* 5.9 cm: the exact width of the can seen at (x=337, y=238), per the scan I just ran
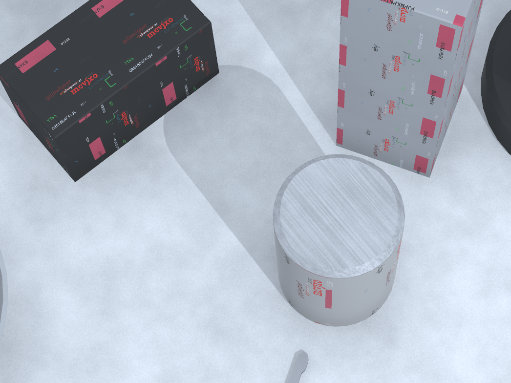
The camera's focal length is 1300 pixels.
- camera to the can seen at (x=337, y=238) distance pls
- 60.1 cm.
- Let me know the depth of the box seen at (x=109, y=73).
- 66.6 cm.
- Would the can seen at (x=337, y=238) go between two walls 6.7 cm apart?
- Yep.
